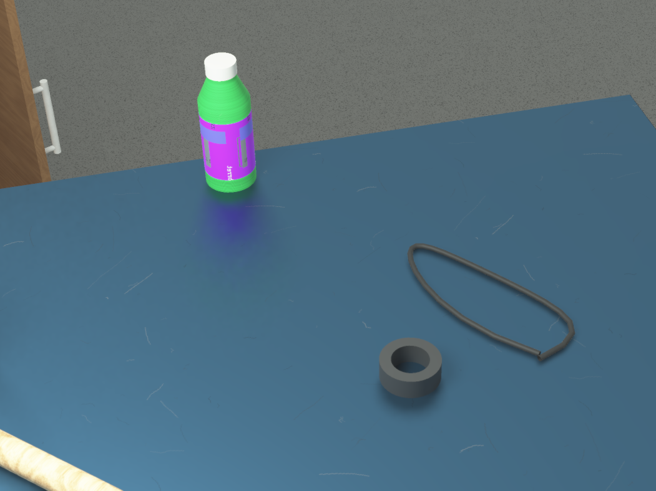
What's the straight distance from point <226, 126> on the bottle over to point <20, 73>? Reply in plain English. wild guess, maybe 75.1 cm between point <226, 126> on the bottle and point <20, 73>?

roughly 63.9 cm

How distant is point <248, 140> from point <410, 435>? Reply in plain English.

My estimate is 36.8 cm.

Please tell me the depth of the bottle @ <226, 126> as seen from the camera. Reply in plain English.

It's 120.6 cm away.

